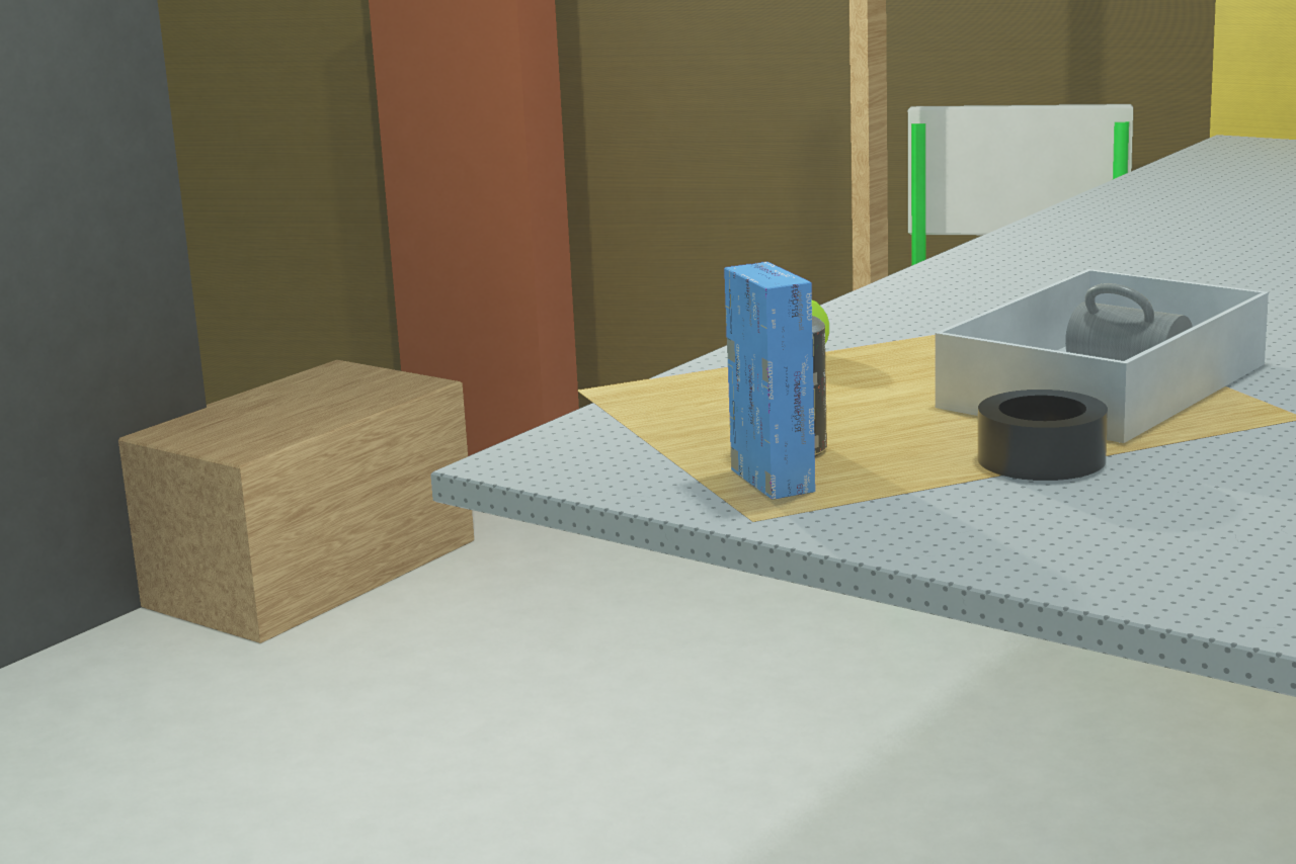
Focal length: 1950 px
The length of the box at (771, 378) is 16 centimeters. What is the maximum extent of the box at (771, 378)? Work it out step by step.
True size = 16.0 cm (from the question)
Answer: 16.0 cm
